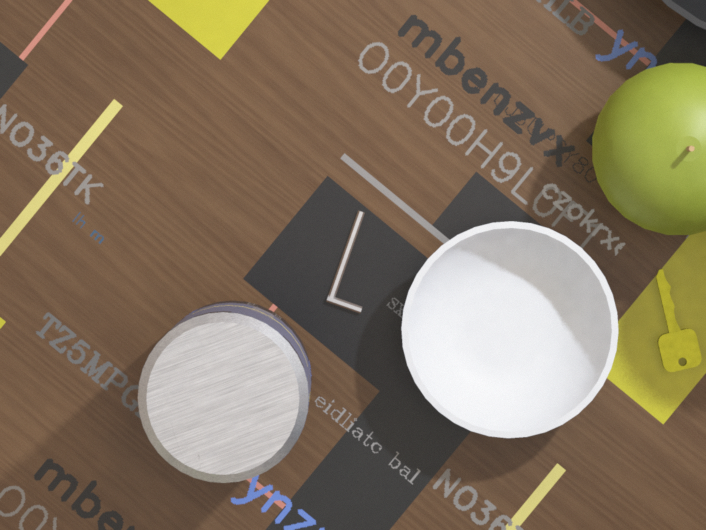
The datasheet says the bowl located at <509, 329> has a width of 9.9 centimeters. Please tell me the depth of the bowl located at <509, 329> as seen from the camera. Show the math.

Physical size ≈ 9.9 cm (as stated)
Edge pixels: (405, 355), (614, 303)
Apparent size = √((614 − 405)² + (355 − 303)²) = 215 px
Focal length ≈ 2700 px
Distance = focal length × physical size ÷ apparent size = 2700 × 9.9 ÷ 215 = 124.3 cm
